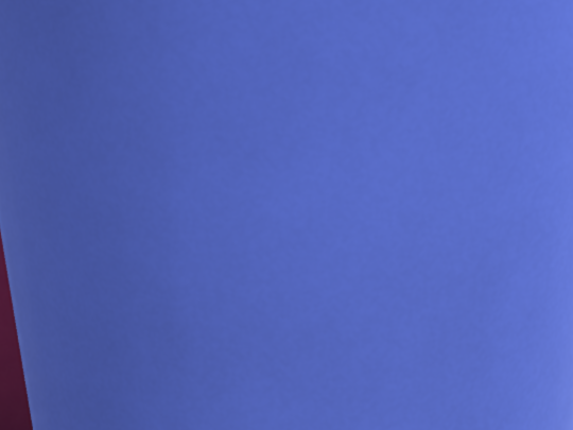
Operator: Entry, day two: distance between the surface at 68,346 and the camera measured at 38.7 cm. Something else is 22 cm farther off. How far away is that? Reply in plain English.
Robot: That comes to 60.7 cm.
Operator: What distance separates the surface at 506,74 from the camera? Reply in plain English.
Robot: In camera coordinates, the surface at 506,74 has a depth of 36.3 cm.
